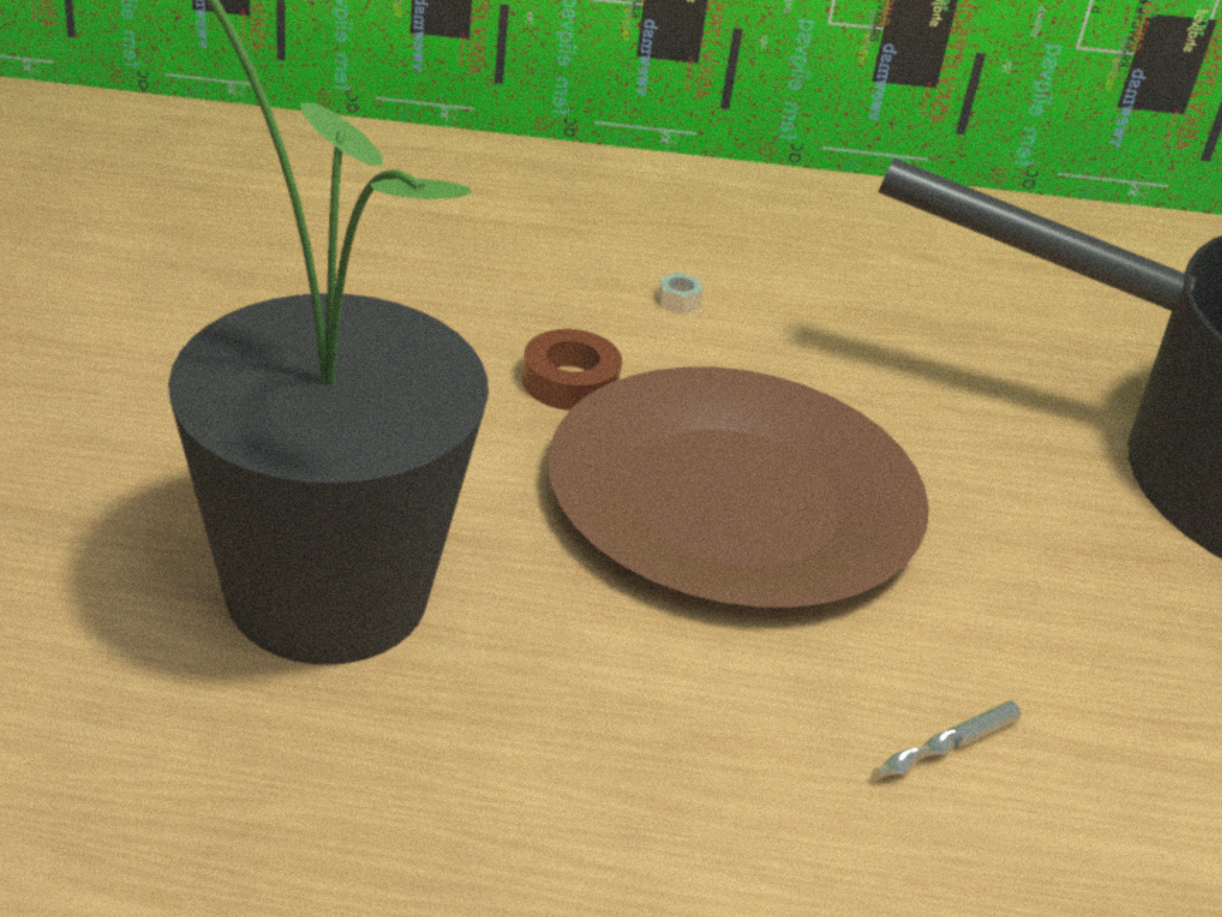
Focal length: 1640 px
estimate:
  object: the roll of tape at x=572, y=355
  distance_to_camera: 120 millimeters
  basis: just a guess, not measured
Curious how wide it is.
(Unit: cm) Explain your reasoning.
Distance from the camera ≈ 97.0 cm
Endpoints: (523, 370), (620, 370)
Span in pixels = 620 - 523 = 97 px
Actual span = distance from the camera × span in pixels / focal length = 97.0 × 97 / 1640 = 5.7 cm
